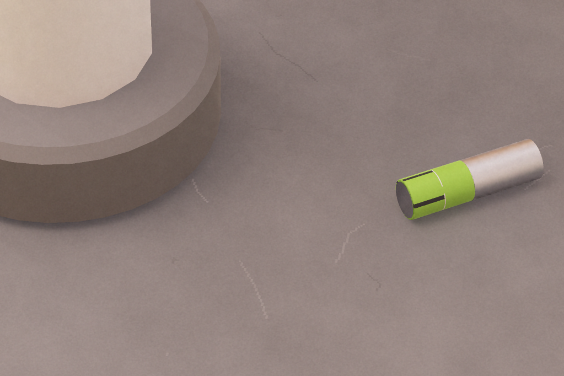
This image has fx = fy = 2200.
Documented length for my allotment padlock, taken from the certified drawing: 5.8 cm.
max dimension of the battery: 5.2 cm
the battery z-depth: 73.9 cm
